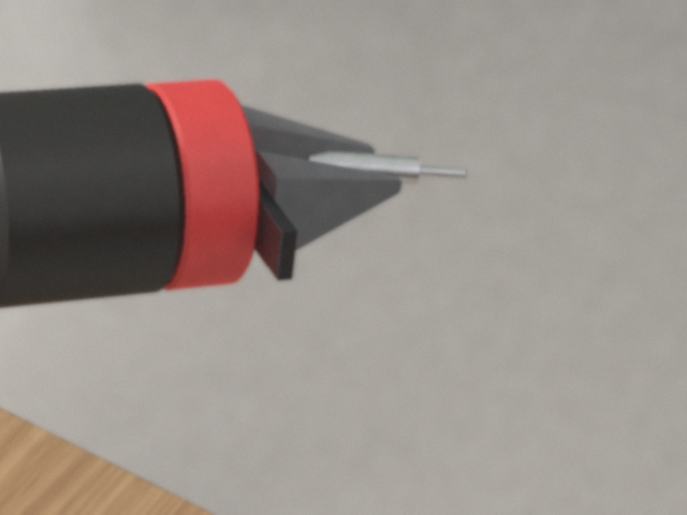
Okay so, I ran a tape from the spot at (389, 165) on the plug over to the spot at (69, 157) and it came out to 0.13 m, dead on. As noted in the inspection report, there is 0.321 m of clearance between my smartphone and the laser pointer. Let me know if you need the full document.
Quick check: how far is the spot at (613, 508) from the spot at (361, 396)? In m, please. 0.299
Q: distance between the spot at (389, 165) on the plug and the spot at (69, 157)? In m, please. 0.13
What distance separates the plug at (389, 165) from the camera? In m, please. 0.839
